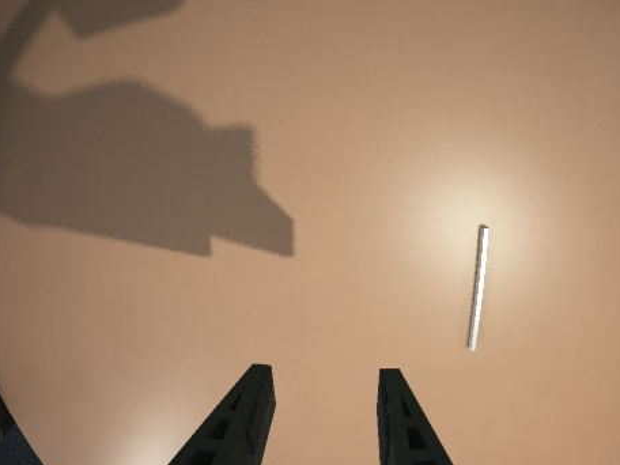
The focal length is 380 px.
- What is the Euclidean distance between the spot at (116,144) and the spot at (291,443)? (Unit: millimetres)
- Around 217 millimetres.
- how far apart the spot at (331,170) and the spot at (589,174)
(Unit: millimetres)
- Straight line: 138 millimetres.
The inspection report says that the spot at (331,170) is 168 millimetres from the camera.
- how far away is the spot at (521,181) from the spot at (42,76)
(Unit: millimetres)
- 261 millimetres
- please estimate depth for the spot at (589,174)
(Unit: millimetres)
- It's 152 millimetres away.
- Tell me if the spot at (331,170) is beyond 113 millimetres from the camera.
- yep
